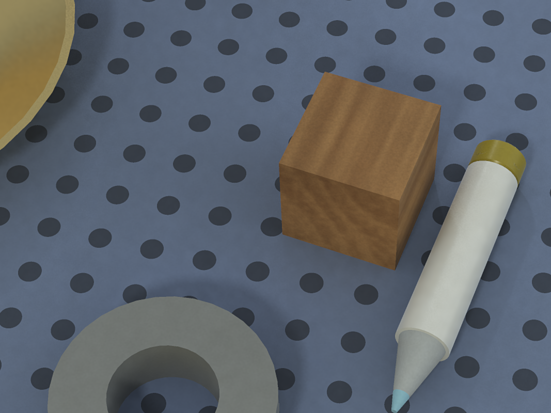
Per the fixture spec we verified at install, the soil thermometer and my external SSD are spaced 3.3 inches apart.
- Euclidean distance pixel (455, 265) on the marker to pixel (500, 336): 1 inch.
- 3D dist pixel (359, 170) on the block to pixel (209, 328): 2.5 inches.
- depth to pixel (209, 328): 16.7 inches.
